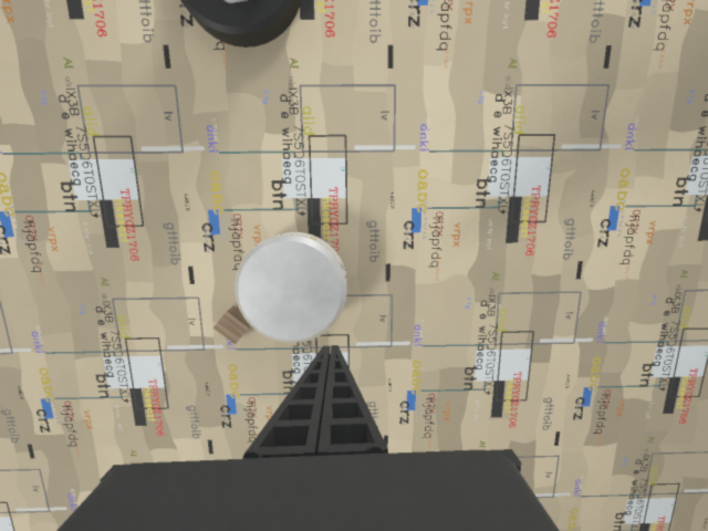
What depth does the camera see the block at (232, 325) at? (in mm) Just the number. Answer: 249
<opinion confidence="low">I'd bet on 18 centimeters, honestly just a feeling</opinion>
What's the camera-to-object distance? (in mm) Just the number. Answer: 249
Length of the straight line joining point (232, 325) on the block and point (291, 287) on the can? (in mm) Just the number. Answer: 69
